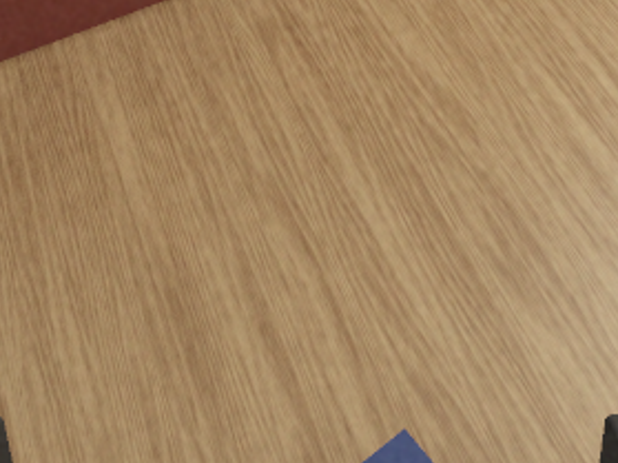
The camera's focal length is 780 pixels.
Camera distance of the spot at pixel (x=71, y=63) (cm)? About 43.9 centimetres.
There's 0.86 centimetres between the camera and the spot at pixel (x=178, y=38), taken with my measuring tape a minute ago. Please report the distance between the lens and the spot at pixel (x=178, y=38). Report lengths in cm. I think there's been a mix-up: it looks like 43.6 centimetres, not 0.86 centimetres.
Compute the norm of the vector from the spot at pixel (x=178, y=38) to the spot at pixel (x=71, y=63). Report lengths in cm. About 6 centimetres.
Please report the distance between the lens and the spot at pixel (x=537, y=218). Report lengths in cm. About 33.9 centimetres.
